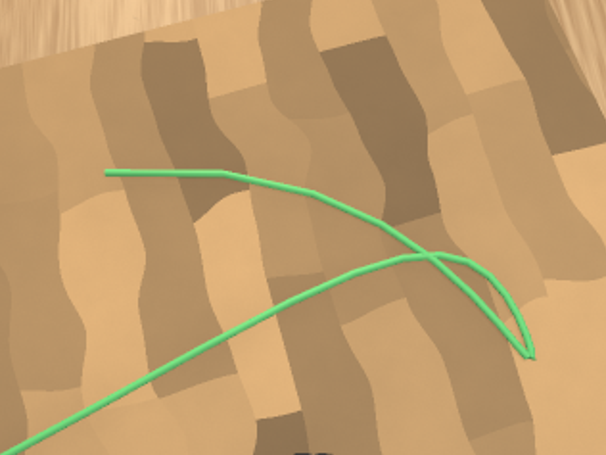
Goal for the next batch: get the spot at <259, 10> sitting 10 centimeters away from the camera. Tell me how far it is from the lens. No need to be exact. About 32 centimeters.
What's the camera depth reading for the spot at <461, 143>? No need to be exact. 29 centimeters from the camera.
